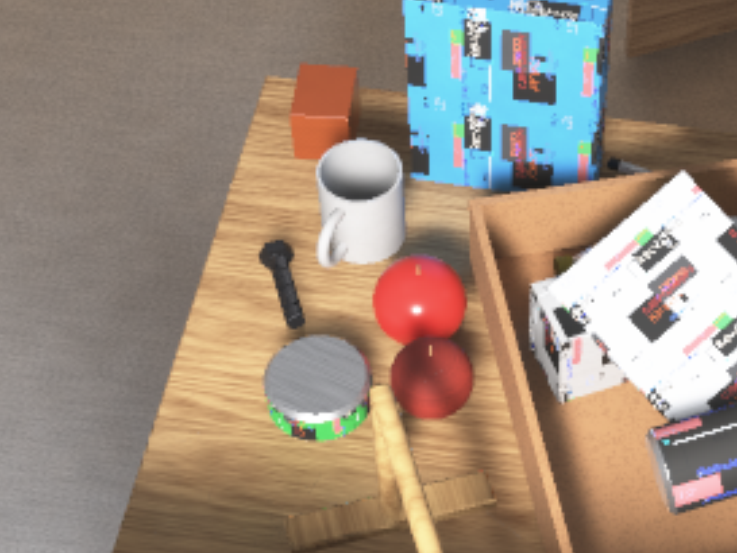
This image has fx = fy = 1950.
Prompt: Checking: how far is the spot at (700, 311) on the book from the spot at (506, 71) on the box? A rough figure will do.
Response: 0.3 metres

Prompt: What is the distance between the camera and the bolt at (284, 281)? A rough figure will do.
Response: 1.6 metres

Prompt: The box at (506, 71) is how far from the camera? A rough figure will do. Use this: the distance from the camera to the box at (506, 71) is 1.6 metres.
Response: 1.6 metres

